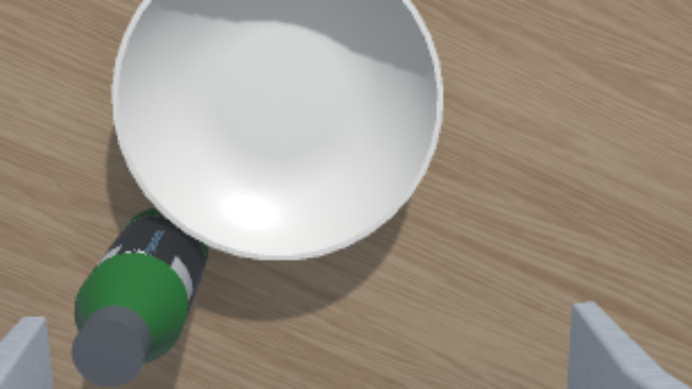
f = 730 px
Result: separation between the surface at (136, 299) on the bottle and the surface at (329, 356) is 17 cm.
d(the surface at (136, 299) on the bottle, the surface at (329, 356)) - 17 cm
